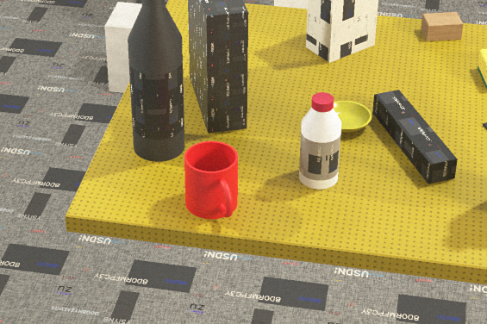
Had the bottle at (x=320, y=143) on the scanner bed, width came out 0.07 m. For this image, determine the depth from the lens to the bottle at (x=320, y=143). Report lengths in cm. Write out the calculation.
Physical size = 7.0 cm (as stated)
Opposite edges: (301, 139), (340, 141)
Size in pixels = sqrt((340 - 301)^2 + (141 - 139)^2) = 39 px
Focal length ≈ 1160 px
Depth = focal length * physical size / size in pixels = 1160 * 7.0 / 39 = 208.2 cm
